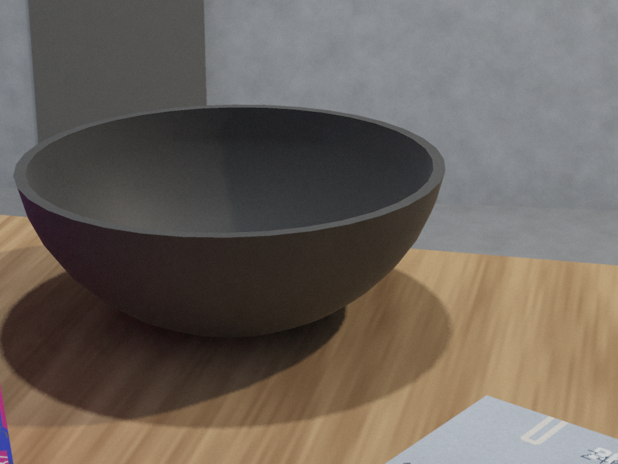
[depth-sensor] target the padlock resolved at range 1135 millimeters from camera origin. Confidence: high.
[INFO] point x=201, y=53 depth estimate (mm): 2697
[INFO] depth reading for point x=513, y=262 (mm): 401
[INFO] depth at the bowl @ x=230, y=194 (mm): 409
